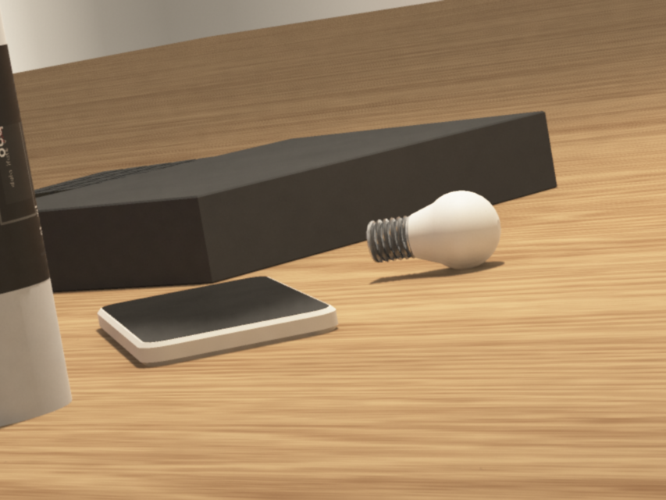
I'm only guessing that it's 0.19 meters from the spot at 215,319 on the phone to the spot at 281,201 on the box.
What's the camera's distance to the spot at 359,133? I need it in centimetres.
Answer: 133.3 cm
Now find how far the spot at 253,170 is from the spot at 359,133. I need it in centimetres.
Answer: 14.9 cm
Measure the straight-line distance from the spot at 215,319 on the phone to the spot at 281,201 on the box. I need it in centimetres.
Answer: 22.6 cm
